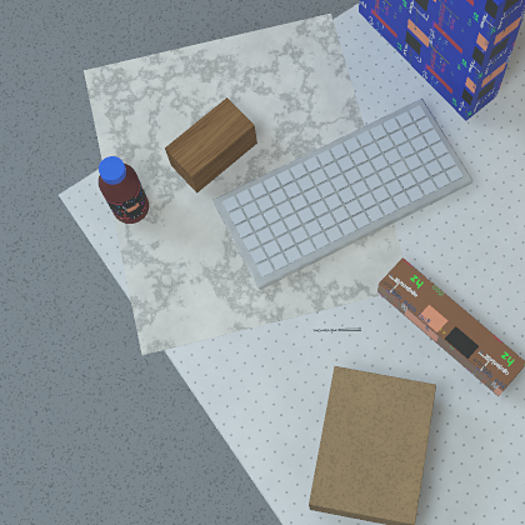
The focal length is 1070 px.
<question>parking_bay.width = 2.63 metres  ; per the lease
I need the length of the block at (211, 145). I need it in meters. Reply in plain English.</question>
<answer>The span of the block at (211, 145) along its longest direction is 0.11 metres.</answer>
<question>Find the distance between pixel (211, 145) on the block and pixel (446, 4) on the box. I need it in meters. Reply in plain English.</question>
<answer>The 3D distance between pixel (211, 145) on the block and pixel (446, 4) on the box comes to 0.33 metres.</answer>
